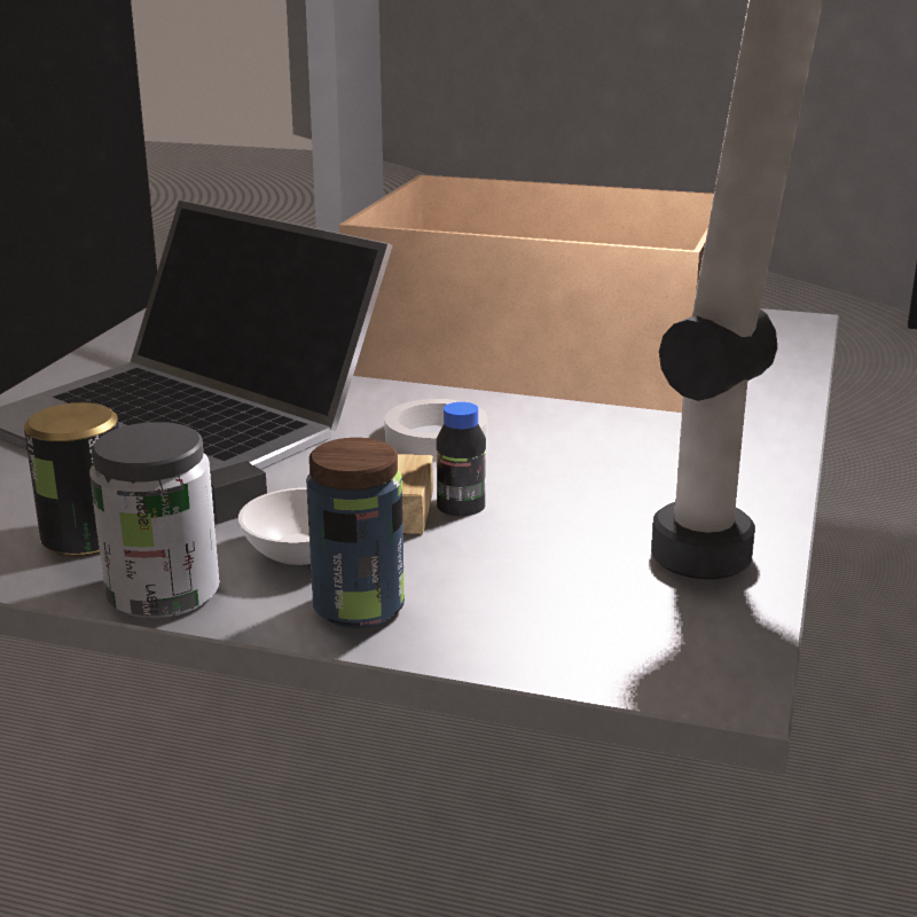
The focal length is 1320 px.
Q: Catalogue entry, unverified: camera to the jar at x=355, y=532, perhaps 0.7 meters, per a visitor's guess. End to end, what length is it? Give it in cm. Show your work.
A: Depth: about 96.4 cm
Opposite edges: (353, 438), (357, 627)
Span in the image = sqrt((357 - 353)^2 + (627 - 438)^2) = 189 px
True span = depth * span in the image / focal length = 96.4 * 189 / 1320 = 13.8 cm
